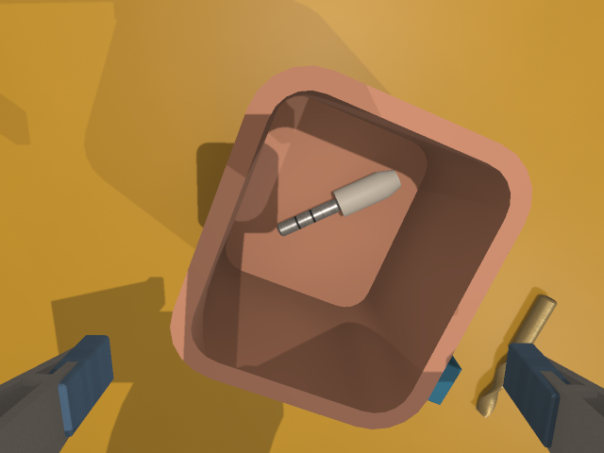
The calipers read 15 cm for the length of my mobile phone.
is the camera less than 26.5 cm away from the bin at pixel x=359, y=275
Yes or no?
Yes.

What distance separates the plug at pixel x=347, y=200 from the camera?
That's 19.7 cm.

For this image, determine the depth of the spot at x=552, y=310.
Depth: 22.3 cm.

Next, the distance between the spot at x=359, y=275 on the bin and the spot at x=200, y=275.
About 10.6 cm.

